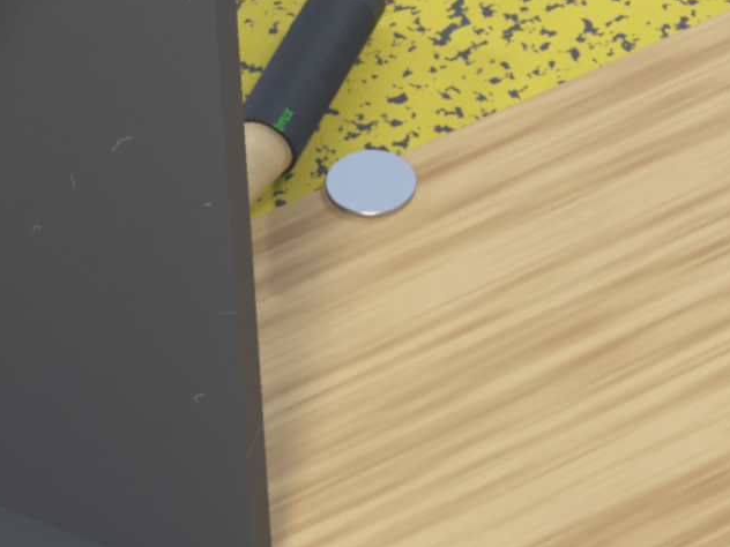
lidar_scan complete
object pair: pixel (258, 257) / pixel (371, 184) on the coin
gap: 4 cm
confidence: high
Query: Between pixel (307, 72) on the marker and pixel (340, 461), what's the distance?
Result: 12.8 cm
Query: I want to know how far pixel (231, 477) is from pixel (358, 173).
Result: 16.8 cm
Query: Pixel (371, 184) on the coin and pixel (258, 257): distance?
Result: 4 cm
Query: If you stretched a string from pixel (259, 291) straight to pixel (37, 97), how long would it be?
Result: 19.2 cm
